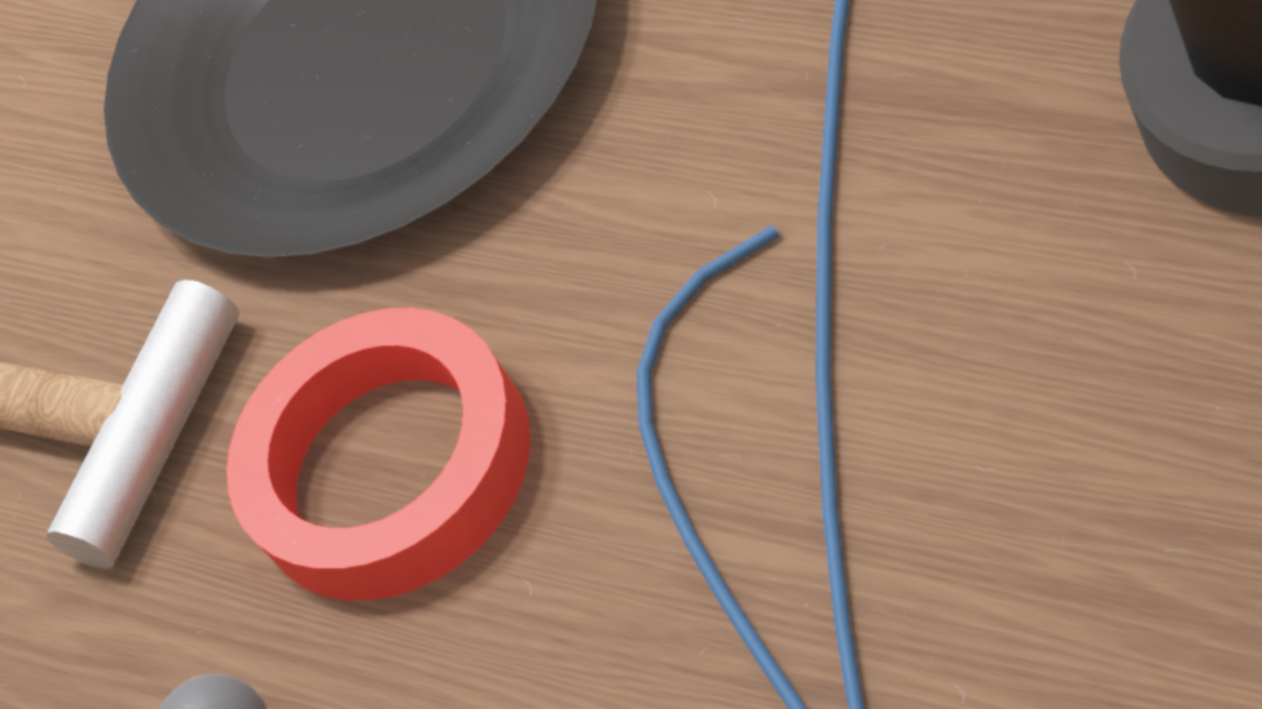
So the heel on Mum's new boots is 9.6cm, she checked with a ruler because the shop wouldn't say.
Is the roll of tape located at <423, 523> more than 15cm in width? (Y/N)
N.

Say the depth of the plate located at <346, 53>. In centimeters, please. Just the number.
126.4

